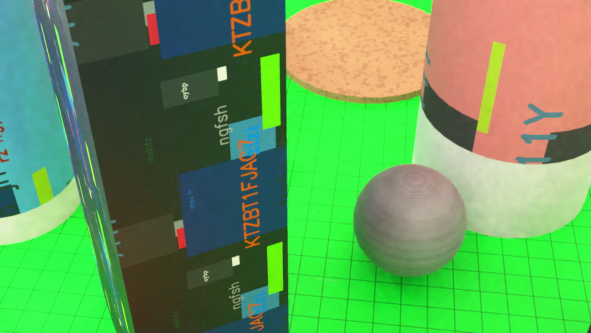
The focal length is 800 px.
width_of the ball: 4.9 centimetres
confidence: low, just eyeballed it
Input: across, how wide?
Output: 4.2 centimetres.
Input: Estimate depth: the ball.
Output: 28.4 centimetres.
